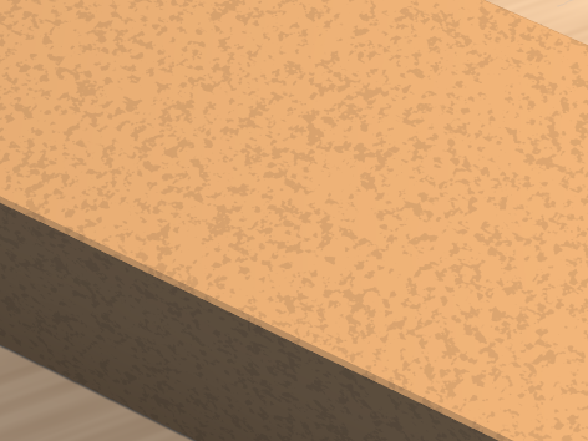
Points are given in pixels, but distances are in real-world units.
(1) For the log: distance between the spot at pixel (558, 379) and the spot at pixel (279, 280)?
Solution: 55 mm
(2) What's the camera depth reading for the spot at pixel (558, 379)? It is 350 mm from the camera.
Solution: 350 mm
